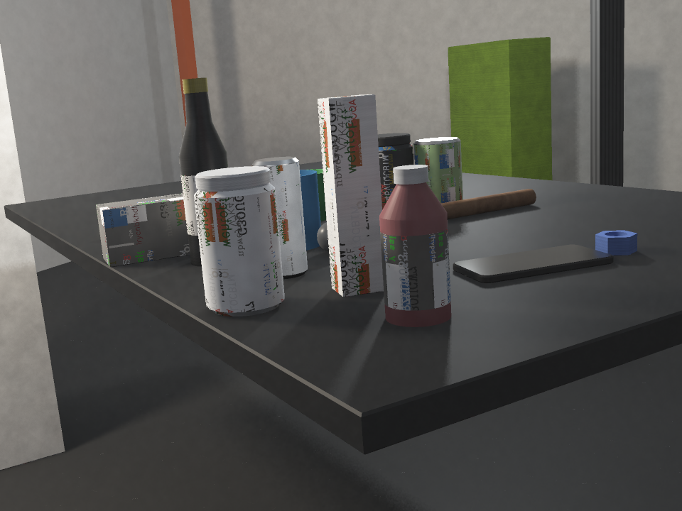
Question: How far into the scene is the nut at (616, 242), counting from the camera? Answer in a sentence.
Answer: The nut at (616, 242) is at a depth of 34.7in.

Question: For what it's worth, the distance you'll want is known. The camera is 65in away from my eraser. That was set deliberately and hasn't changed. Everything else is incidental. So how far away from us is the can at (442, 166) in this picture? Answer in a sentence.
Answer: The camera is separated from the can at (442, 166) by 48.3in.

